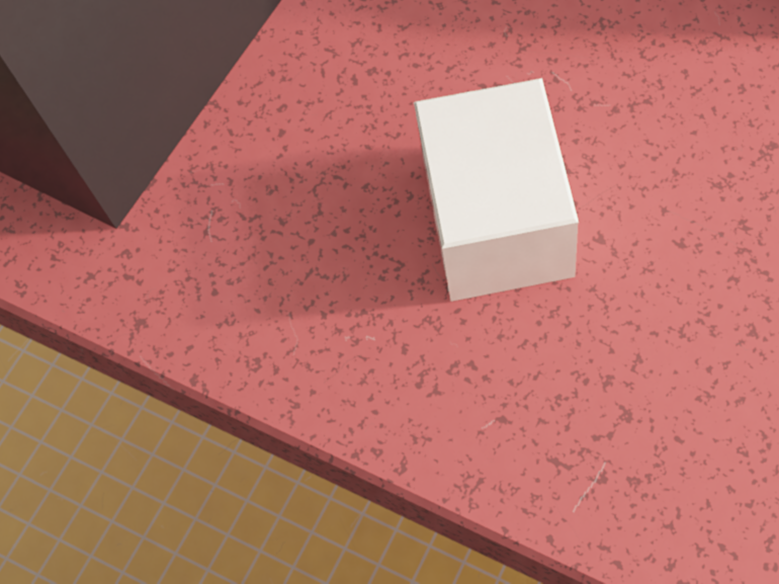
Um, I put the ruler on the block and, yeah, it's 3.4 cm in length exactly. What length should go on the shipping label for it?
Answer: 3.4 cm
